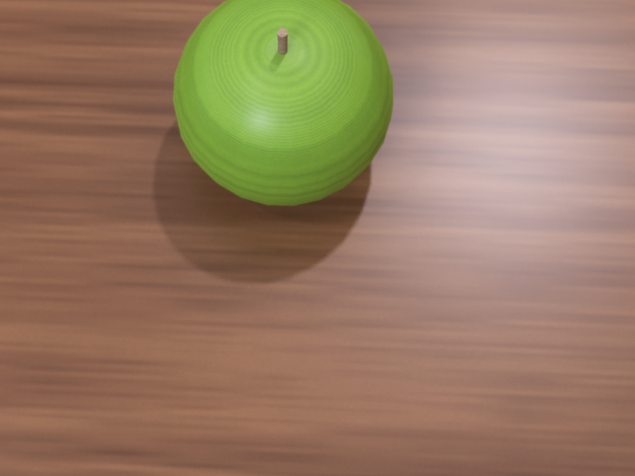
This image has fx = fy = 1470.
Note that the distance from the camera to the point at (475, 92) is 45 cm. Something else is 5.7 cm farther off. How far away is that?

50.7 cm

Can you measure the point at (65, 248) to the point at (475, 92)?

roughly 13.3 cm

